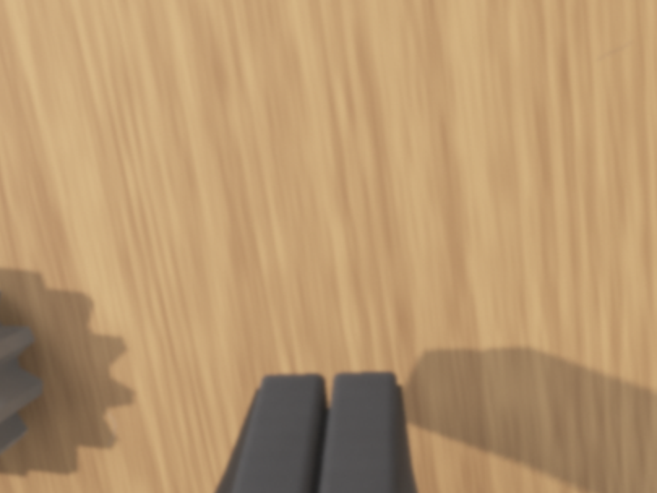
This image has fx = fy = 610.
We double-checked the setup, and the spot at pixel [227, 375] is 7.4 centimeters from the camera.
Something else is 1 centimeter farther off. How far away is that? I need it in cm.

It works out to 8.4 centimeters.

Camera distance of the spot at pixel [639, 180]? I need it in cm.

6.3 centimeters from the camera.

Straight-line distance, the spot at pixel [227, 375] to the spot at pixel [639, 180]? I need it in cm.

5.2 centimeters

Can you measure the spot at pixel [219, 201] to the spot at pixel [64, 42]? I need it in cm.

I get 2.4 centimeters.

